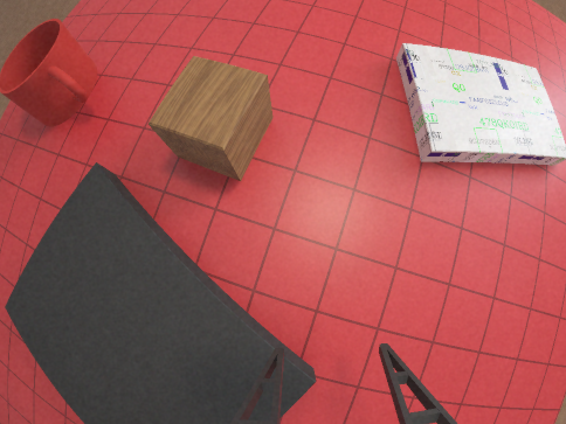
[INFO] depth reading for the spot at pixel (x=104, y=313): 0.19 metres
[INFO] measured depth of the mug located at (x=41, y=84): 0.2 metres
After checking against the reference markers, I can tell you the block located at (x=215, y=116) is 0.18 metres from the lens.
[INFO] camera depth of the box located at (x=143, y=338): 0.18 metres
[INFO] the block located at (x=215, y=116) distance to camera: 0.18 metres
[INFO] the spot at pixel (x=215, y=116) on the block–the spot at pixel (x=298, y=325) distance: 0.15 metres
